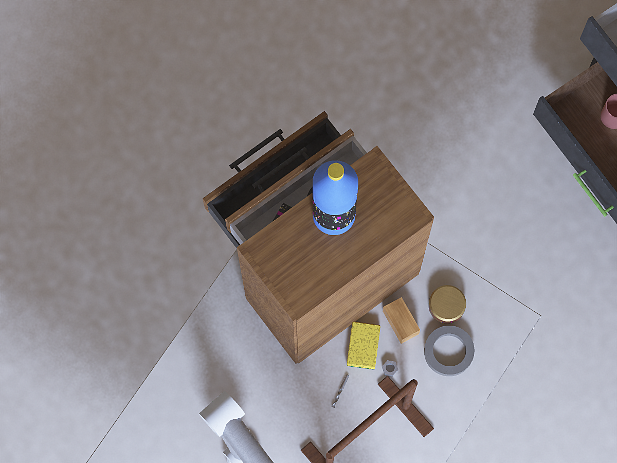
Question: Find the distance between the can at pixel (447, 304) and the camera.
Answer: roughly 390 centimeters

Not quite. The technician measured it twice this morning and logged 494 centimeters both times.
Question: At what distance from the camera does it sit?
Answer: 494 centimeters

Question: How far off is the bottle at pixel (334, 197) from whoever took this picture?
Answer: roughly 410 centimeters

